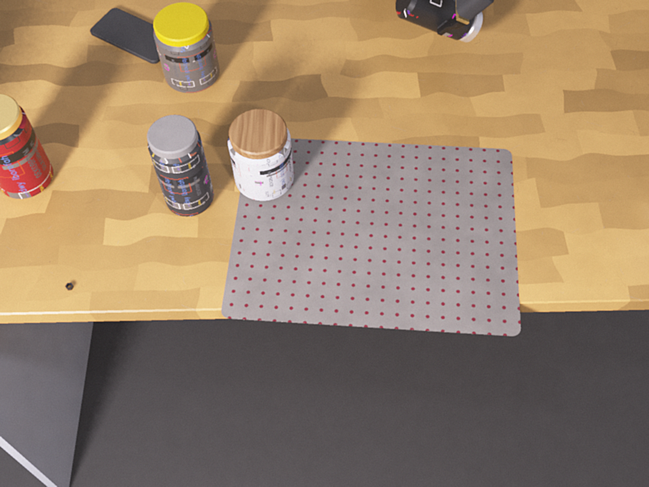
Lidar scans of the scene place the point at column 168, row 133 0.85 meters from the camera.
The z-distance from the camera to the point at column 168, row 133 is 0.85 meters.
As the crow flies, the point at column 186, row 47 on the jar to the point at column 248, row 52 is 0.123 meters.
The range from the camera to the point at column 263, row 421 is 1.561 meters.
